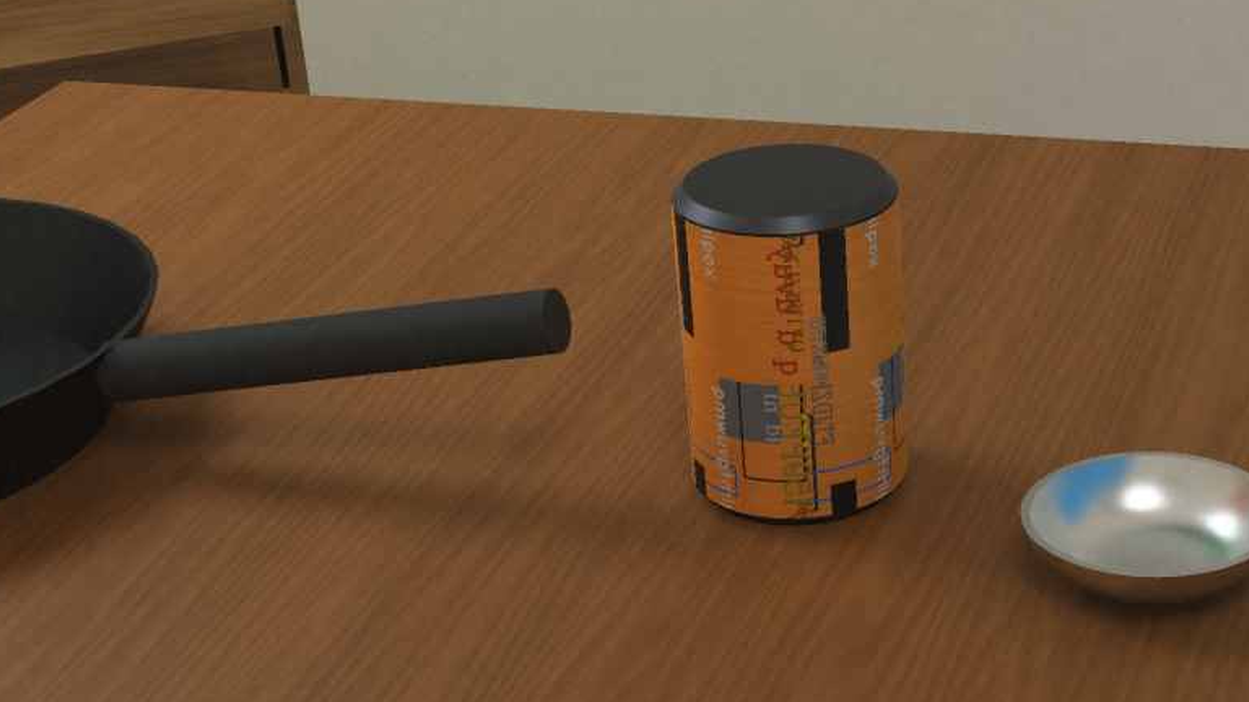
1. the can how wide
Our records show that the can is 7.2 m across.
About 7.2 centimeters, going by the photo. Is 7.2 m a typo?
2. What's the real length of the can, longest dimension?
12.5 centimeters
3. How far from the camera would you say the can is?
79.5 centimeters
